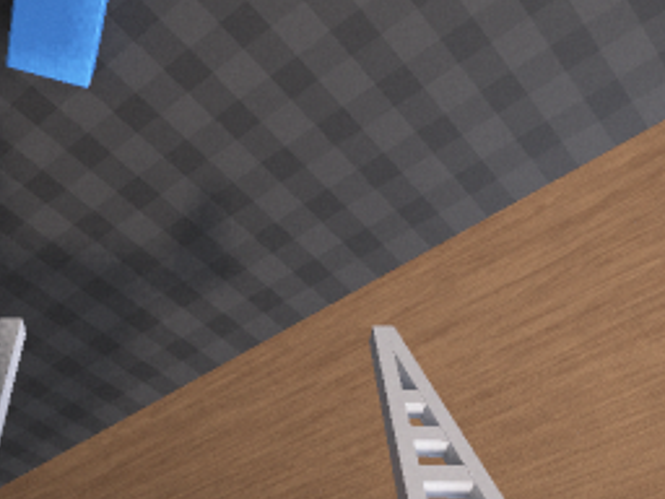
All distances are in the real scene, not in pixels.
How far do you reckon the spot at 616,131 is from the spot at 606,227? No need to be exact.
Roughly 44 inches

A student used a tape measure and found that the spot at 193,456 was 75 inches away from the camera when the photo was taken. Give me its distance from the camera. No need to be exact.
75 inches

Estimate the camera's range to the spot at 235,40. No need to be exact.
Roughly 12 inches

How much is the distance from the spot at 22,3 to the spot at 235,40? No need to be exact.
Roughly 3 inches

